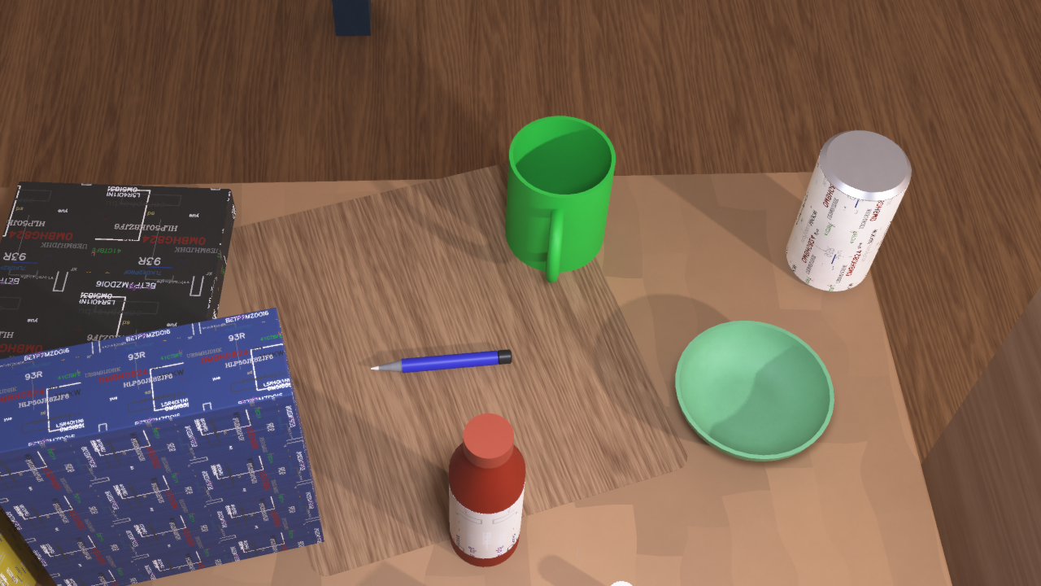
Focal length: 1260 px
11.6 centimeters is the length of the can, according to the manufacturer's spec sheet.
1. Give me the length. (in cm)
11.6 cm
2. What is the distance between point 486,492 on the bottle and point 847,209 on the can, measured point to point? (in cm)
~30.2 cm
